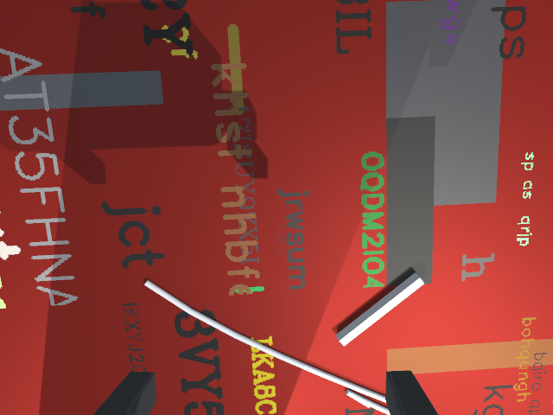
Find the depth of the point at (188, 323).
25.5 centimeters
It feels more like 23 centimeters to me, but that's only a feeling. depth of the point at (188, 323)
25.5 centimeters
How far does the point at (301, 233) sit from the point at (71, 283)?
13.6 centimeters
